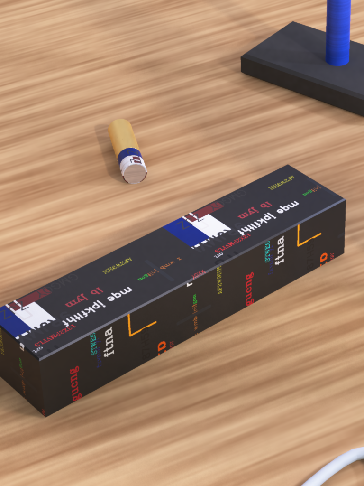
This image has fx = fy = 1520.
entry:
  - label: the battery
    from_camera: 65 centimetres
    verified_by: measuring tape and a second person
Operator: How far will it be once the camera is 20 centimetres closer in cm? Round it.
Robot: 45
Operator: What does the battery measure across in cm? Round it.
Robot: 1
